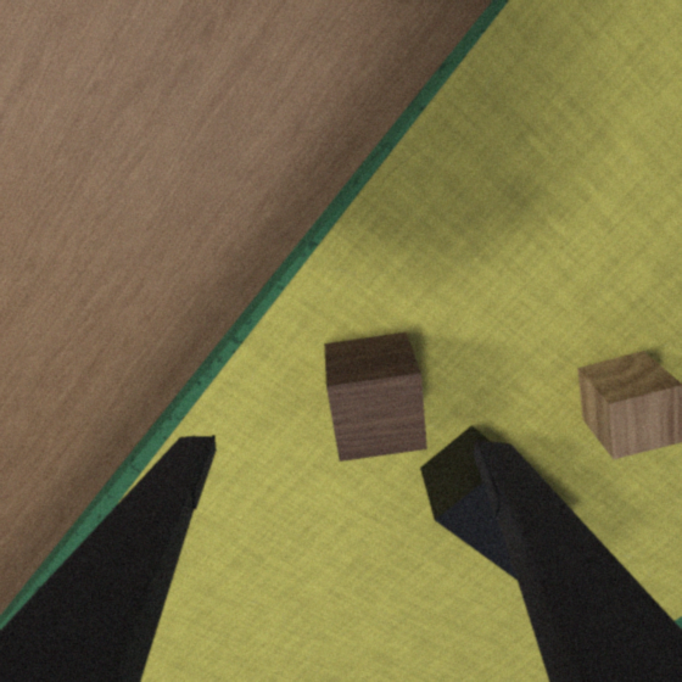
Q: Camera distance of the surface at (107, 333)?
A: 1.216 meters
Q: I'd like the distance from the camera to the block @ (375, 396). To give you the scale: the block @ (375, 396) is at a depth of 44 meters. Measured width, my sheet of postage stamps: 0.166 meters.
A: It looks closer to 0.236 meters, so I'd double-check that 44 meters.
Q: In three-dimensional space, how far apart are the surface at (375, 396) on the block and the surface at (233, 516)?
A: 0.135 meters
